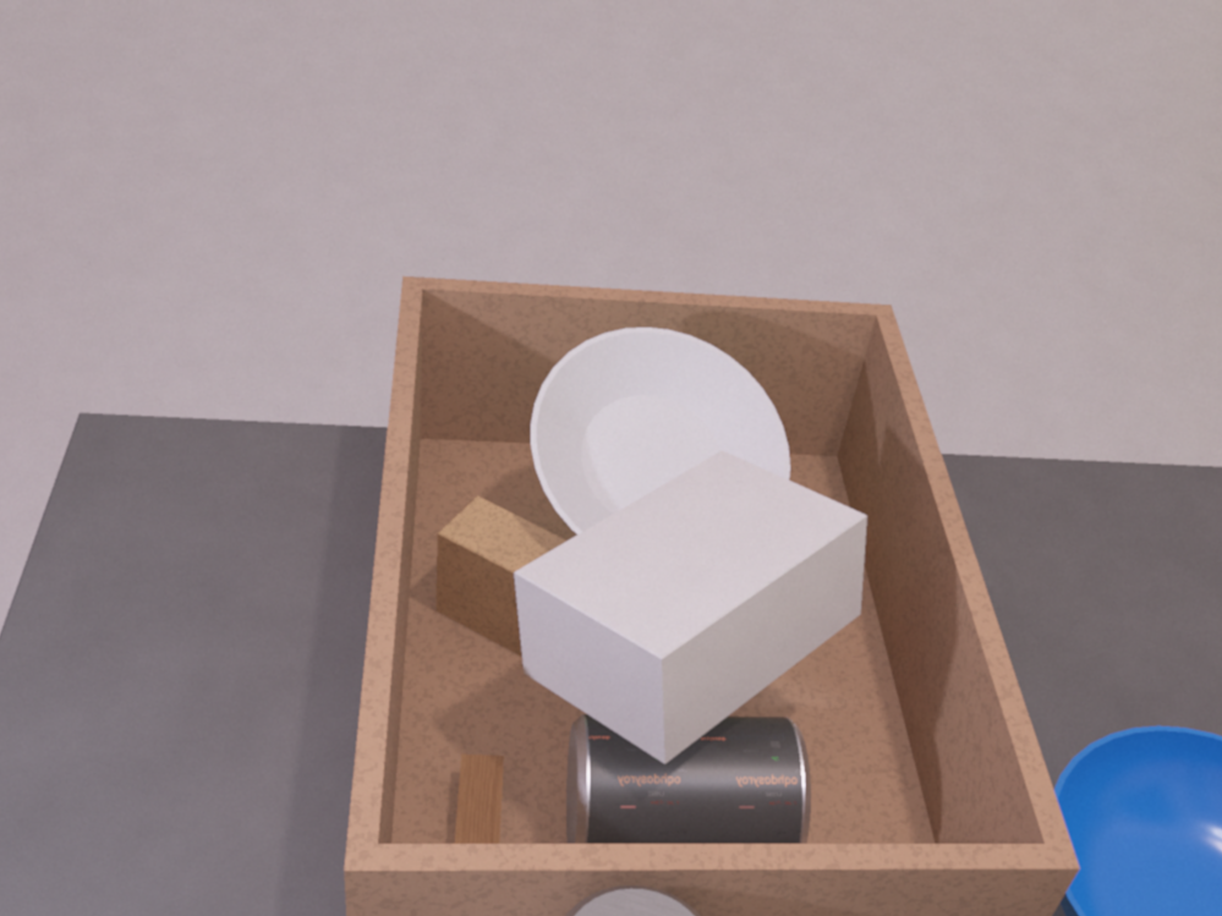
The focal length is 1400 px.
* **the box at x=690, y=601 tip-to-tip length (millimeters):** 159
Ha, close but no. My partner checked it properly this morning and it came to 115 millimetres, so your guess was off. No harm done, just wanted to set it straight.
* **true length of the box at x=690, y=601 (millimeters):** 115
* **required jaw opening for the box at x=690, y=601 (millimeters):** 79
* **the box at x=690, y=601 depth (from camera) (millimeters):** 447
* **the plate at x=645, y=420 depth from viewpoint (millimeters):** 573
